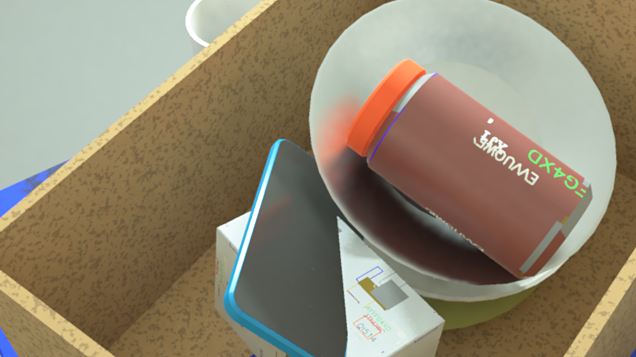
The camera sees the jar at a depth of 524 millimeters.
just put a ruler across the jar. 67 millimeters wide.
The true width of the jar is 67 millimeters.
